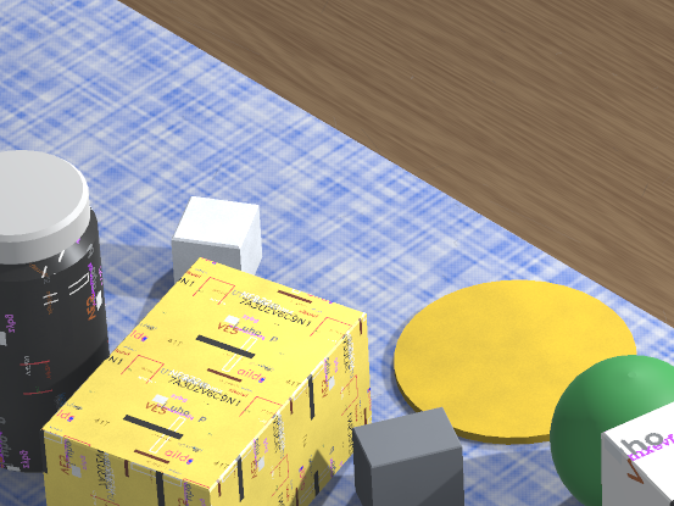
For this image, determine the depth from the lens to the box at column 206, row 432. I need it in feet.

6.9 feet from the camera.

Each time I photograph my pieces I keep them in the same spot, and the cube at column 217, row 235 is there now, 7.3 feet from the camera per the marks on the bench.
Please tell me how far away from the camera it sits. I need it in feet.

Depth: 7.3 feet.

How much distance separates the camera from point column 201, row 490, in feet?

The depth is 6.7 feet.

